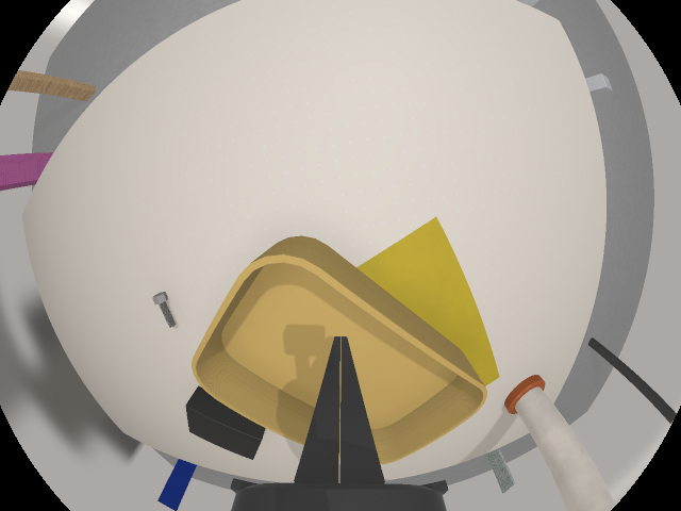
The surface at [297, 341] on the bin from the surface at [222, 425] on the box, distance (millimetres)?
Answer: 199
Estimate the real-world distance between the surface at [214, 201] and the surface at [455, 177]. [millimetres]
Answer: 247
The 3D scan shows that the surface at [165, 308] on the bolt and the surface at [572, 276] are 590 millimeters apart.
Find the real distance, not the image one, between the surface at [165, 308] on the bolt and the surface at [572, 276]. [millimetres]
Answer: 590
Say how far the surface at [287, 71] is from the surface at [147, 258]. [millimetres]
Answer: 282
